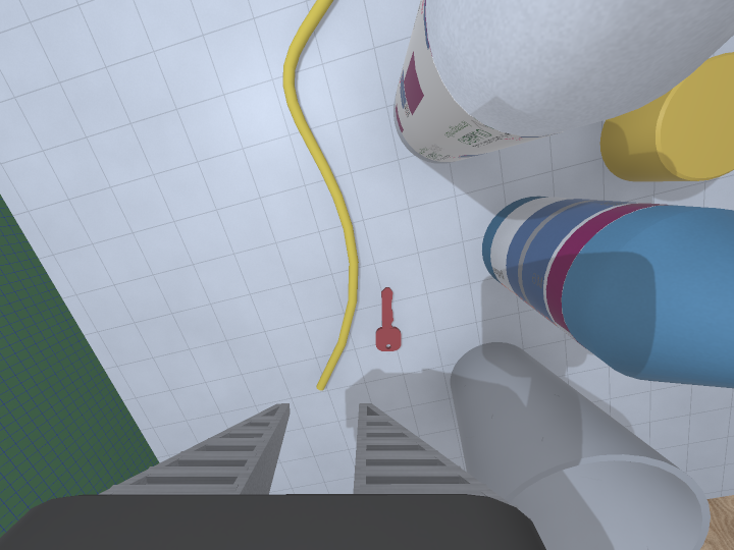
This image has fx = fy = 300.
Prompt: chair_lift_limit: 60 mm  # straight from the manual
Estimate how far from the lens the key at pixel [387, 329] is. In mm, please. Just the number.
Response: 211

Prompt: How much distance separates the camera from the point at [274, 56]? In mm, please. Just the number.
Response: 167

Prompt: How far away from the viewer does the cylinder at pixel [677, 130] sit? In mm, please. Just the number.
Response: 140

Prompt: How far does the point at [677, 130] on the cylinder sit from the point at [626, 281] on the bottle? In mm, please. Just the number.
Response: 109

